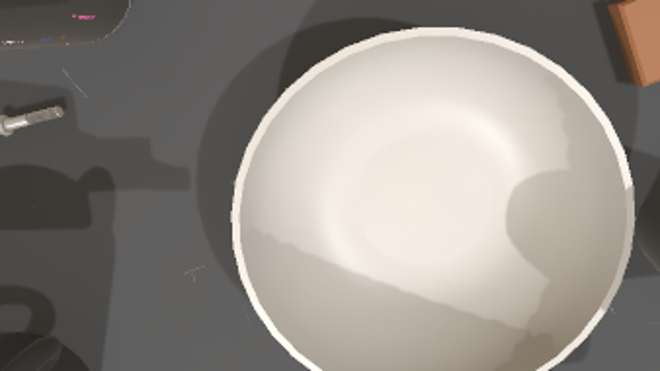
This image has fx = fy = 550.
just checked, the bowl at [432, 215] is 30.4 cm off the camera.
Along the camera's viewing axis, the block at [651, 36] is 25.7 cm out.
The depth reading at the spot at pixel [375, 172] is 30 cm.
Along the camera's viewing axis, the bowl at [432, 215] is 30.4 cm out.
